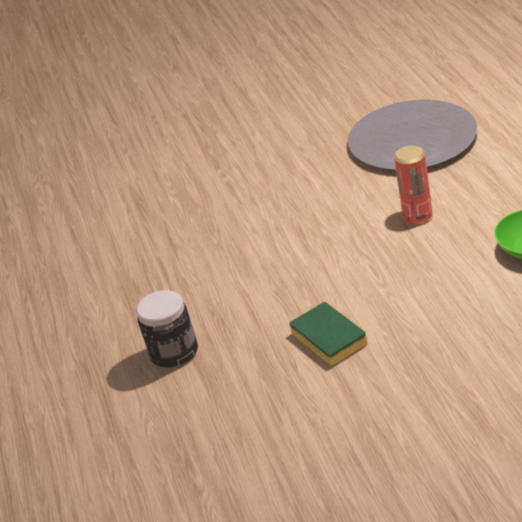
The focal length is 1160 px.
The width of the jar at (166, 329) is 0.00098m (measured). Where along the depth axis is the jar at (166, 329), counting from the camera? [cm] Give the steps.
0.00098m can't be right, so I'll go by the picture.
Physical size ≈ 7.6 cm
Endpoints: (142, 337), (190, 321)
Apparent size = √((190 − 142)² + (337 − 321)²) = 51 px
Distance = focal length × physical size ÷ apparent size = 1160 × 7.6 ÷ 51 = 172.9 cm
